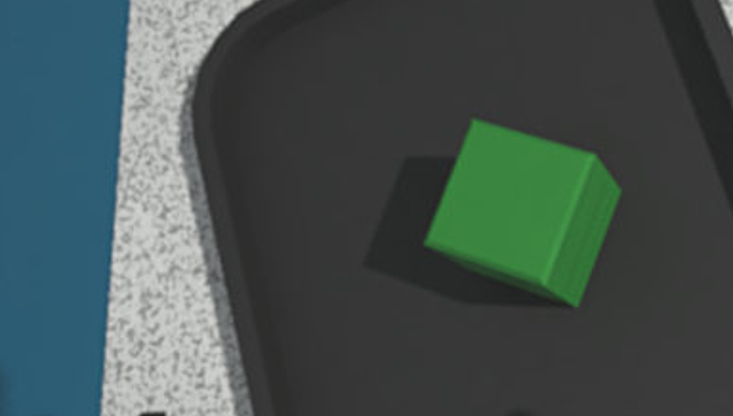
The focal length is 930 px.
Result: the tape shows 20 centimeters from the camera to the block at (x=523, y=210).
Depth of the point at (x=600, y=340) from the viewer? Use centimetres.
21.5
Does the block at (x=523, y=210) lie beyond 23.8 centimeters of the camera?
no
